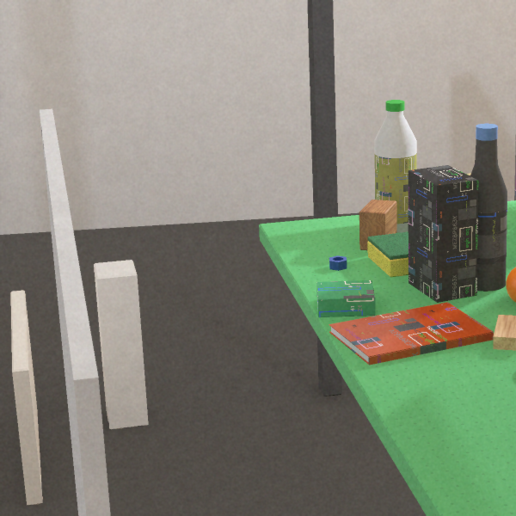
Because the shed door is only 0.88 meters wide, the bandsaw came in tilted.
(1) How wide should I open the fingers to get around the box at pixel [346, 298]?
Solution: approximately 0.08 meters
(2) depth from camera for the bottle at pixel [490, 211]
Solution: approximately 1.83 meters
